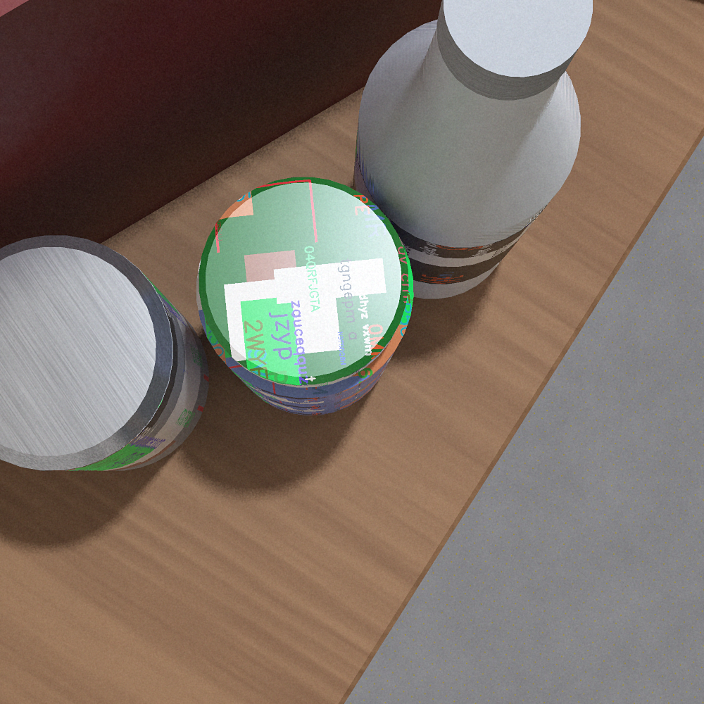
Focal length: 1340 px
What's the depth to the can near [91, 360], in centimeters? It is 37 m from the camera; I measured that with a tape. That 37 m doesn't fit this picture. I'd estimate 37 cm.
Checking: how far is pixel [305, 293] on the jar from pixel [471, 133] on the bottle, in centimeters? 6.6 cm
